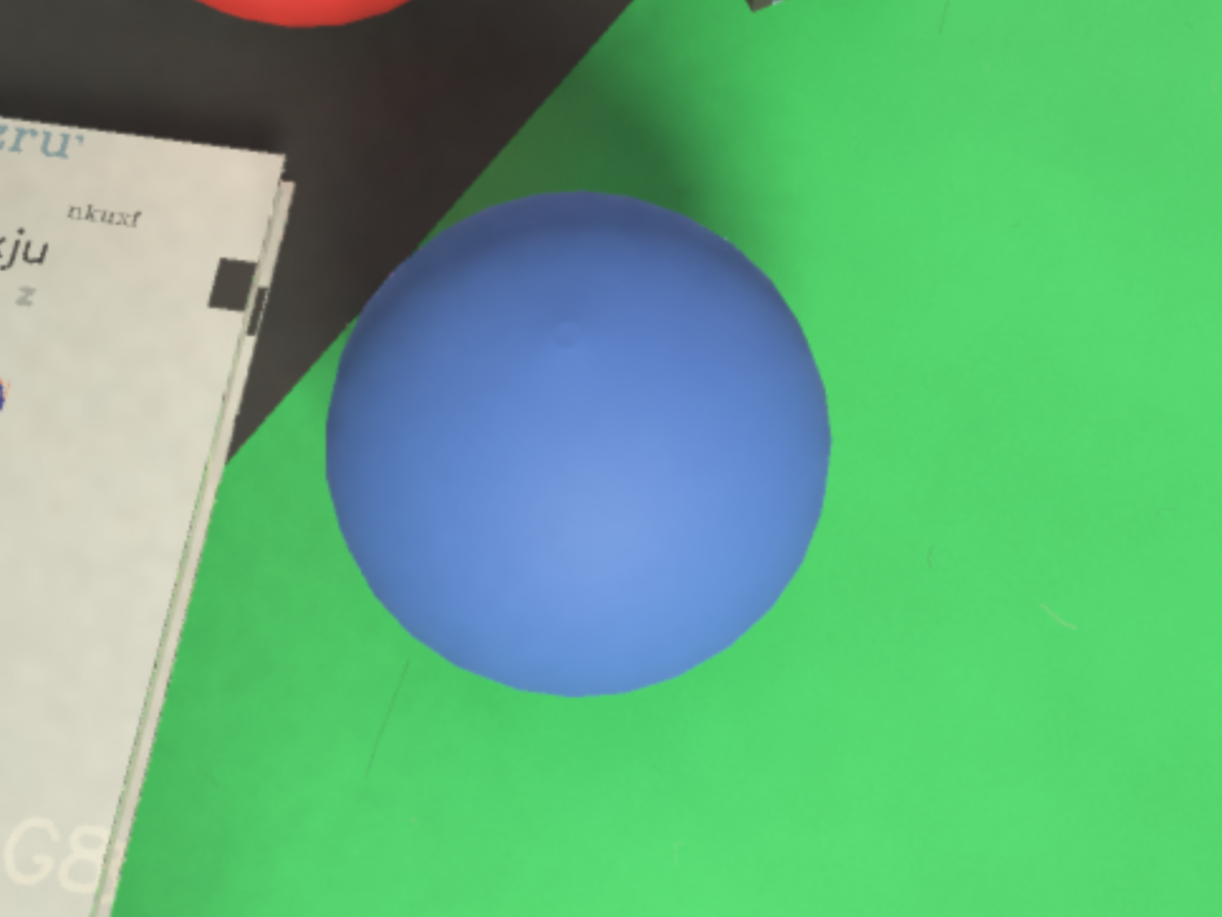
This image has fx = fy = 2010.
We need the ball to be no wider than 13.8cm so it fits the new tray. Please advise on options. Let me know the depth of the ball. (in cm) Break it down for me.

True size ≈ 6.3 cm
Endpoints: (326, 444), (829, 444)
Size in the image = 829 − 326 = 503 px
Depth = focal length × true size / size in the image = 2010 × 6.3 / 503 = 25.2 cm
